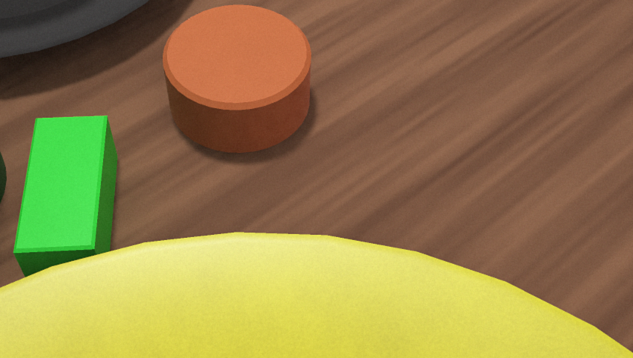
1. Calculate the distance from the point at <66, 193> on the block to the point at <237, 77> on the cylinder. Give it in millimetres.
59 mm
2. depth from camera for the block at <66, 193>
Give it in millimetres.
217 mm
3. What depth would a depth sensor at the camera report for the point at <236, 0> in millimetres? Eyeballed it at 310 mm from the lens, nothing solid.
295 mm
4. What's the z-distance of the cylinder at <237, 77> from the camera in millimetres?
241 mm
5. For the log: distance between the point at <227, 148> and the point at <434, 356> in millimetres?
92 mm
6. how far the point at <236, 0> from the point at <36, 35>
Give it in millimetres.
71 mm
